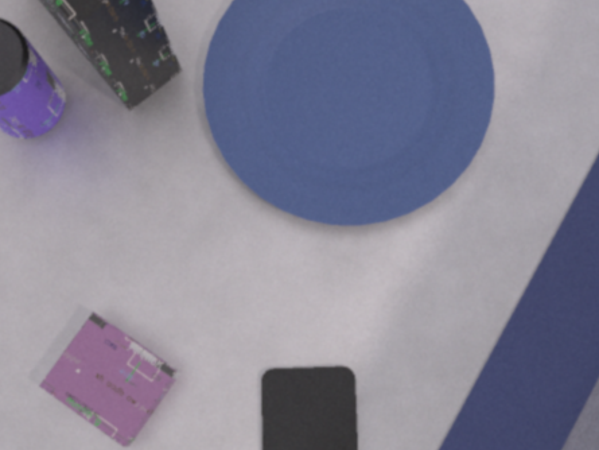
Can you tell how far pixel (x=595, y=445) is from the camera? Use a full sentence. Pixel (x=595, y=445) has a depth from the camera of 53.4 in.
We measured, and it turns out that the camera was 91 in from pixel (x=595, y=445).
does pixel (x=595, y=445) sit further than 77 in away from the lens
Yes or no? Yes.
